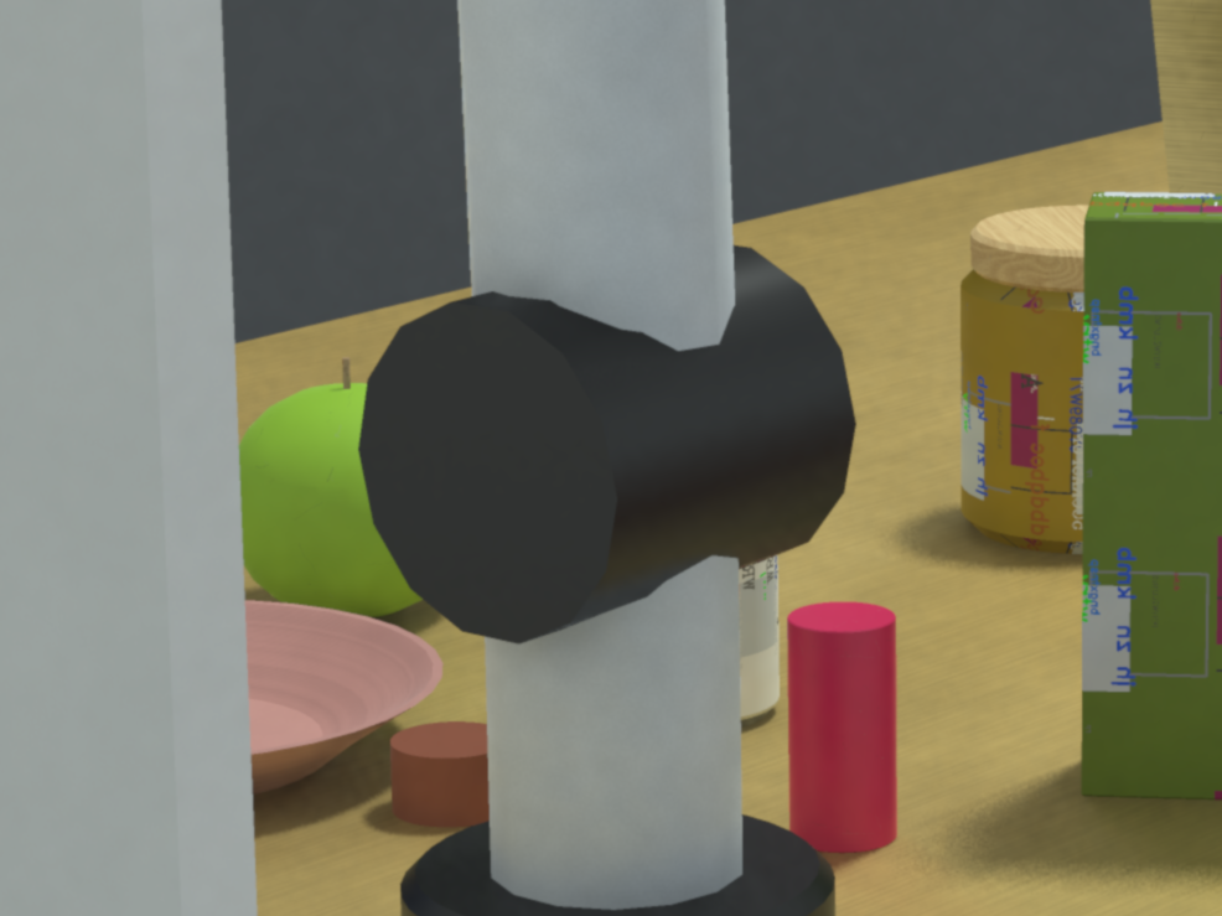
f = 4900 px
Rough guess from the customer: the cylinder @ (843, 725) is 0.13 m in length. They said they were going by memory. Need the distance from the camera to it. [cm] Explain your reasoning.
Real size: about 7.1 cm
Endpoints: (841, 601), (843, 852)
Size in pixels = sqrt((843 - 841)^2 + (852 - 601)^2) = 251 px
Depth = focal length * real size / size in pixels = 4900 * 7.1 / 251 = 138.6 cm
